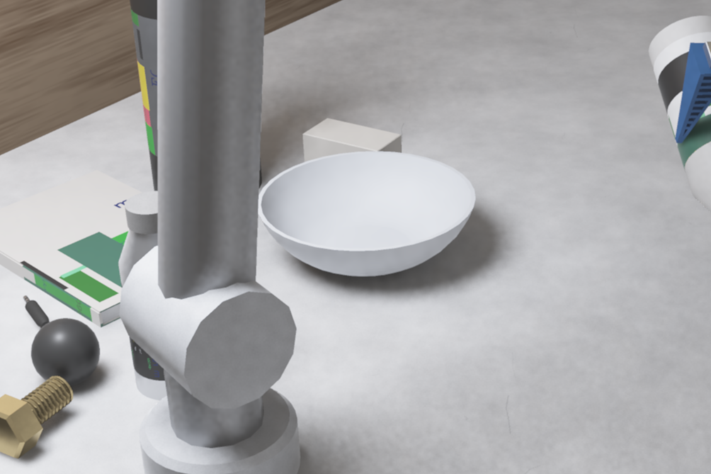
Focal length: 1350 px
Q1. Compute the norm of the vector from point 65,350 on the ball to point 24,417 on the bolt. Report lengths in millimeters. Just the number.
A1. 60

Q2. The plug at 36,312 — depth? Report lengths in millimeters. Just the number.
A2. 916

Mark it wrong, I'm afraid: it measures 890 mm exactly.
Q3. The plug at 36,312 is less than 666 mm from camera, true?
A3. no

